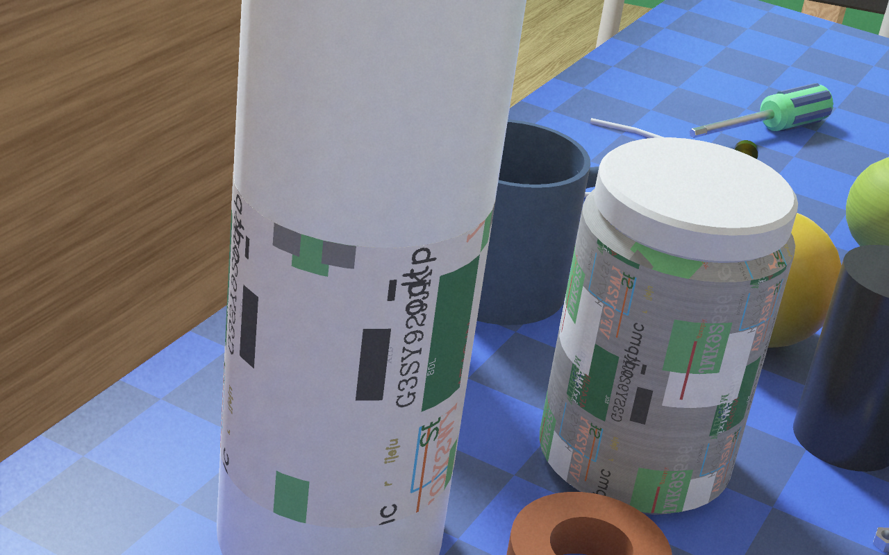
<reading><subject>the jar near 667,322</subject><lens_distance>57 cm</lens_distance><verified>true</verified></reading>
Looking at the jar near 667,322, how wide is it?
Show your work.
Depth = 57.0 cm (your figure)
Edges: (565, 296), (765, 353)
Size in pixels = sqrt((765 - 565)^2 + (353 - 296)^2) = 208 px
Focal length ≈ 1440 px
True size = depth * size in pixels / focal length = 57.0 * 208 / 1440 = 8.2 cm
